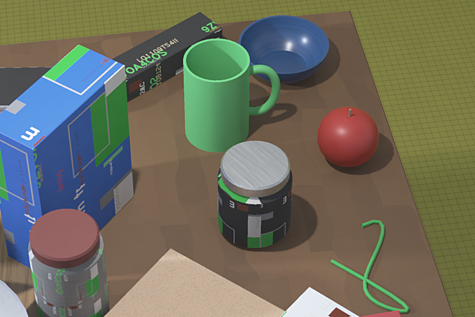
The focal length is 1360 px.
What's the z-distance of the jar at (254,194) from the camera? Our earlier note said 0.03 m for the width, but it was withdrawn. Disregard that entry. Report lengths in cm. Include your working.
Real size ≈ 7.8 cm
Edge pixels: (218, 194), (291, 194)
Size in the image = 291 - 218 = 73 px
Distance from the camera = focal length * real size / size in the image = 1360 * 7.8 / 73 = 145.3 cm
